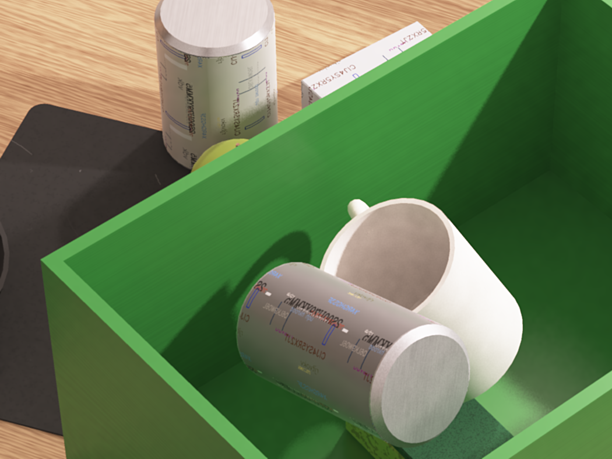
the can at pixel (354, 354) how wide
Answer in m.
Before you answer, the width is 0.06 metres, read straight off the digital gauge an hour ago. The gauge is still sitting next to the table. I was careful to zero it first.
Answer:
0.06 metres
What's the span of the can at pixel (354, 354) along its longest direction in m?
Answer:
0.12 metres
